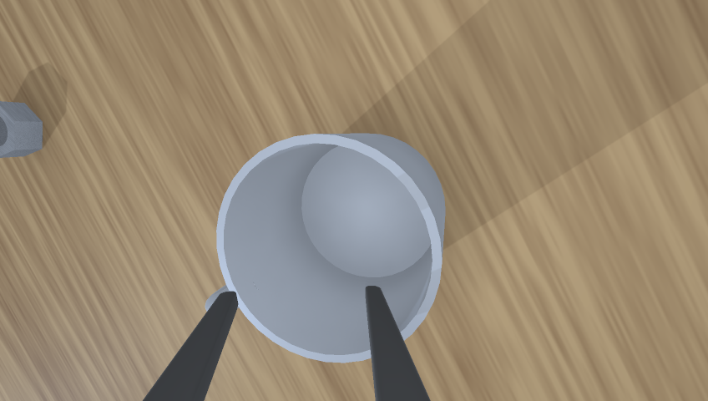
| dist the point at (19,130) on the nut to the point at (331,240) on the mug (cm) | 21 |
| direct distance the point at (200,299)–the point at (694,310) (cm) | 27 |
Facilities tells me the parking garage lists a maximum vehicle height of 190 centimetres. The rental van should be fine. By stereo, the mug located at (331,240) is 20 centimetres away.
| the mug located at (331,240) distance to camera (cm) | 20 |
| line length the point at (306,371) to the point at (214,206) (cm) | 11 |
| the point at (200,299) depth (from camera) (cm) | 23 |
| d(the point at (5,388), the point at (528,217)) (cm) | 42 |
